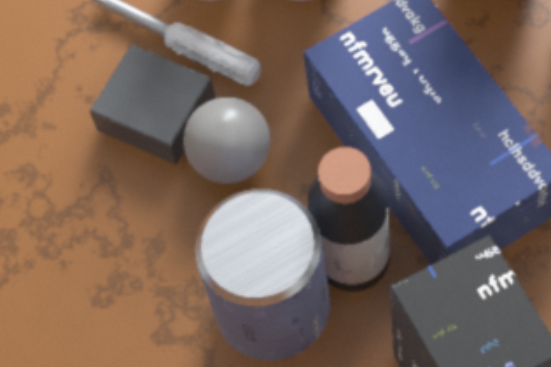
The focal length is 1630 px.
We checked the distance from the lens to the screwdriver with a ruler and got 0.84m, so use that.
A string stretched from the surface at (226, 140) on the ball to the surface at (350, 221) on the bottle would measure 0.095m.
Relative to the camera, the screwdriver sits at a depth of 0.84m.
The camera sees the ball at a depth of 0.785m.
